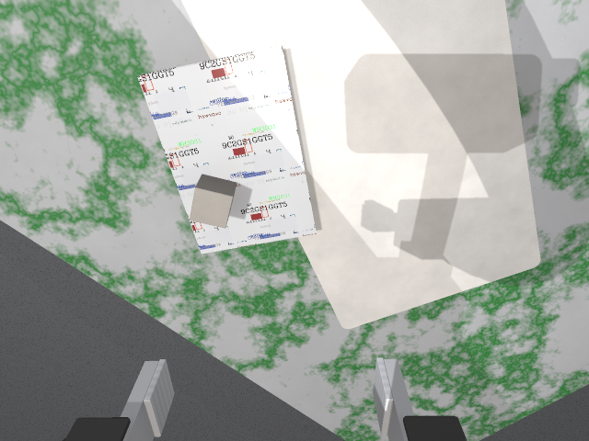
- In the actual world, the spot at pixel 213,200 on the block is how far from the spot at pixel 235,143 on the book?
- 0.053 m.
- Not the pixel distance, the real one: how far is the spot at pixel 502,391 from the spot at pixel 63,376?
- 1.876 m.
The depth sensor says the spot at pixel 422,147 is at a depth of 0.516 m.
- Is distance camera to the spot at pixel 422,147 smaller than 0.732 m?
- Yes.
